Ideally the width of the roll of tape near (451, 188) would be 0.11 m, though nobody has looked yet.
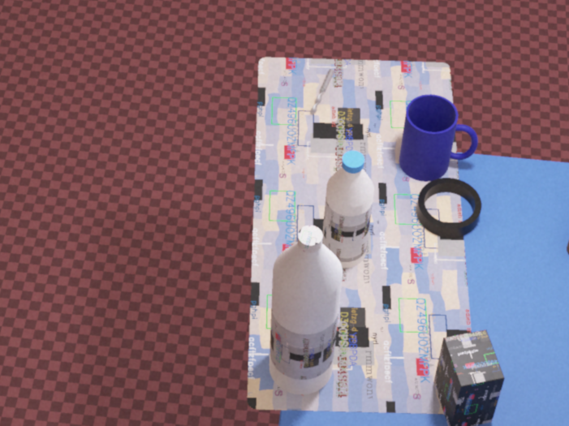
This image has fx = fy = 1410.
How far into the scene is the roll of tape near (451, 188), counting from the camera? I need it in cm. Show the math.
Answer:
Actual size ≈ 9.6 cm
Edges: (416, 207), (480, 207)
Size in the image = 480 − 416 = 64 px
Depth = focal length × actual size / size in the image = 1410 × 9.6 / 64 = 211.5 cm
